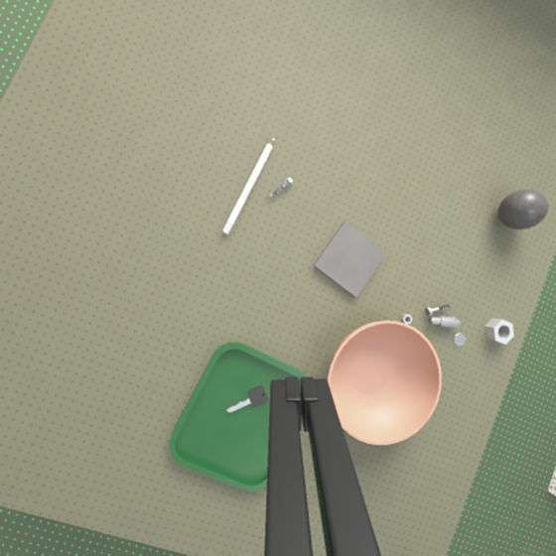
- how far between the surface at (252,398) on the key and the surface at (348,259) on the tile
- 22.2 centimeters
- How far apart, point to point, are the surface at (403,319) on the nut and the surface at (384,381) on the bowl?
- 9.1 centimeters
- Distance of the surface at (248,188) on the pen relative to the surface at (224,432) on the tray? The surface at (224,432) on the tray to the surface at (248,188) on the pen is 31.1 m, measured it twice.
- That 31.1 m doesn't fit this picture. I'd estimate 31.1 centimeters.
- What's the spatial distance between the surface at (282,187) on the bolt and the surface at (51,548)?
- 124.5 centimeters
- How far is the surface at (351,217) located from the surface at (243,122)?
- 19 centimeters
